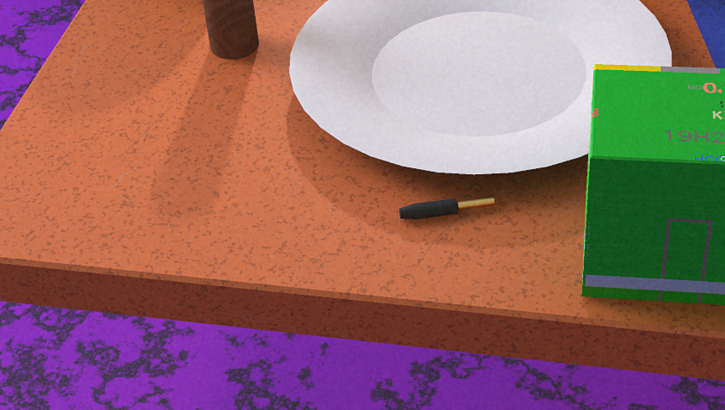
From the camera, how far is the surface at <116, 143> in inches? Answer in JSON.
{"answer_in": 26.9}
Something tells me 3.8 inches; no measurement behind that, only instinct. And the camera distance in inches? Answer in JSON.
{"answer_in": 26.9}
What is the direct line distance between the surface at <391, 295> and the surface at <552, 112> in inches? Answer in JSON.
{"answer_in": 5.7}
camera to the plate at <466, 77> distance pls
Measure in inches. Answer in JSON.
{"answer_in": 27.5}
